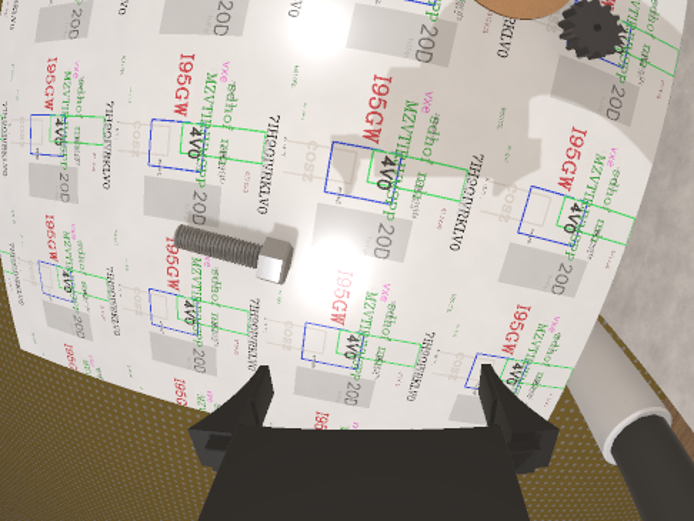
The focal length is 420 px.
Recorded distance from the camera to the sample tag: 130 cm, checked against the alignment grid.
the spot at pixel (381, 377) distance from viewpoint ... 36 cm
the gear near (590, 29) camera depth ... 22 cm
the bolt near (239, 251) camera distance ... 31 cm
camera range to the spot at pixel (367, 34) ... 26 cm
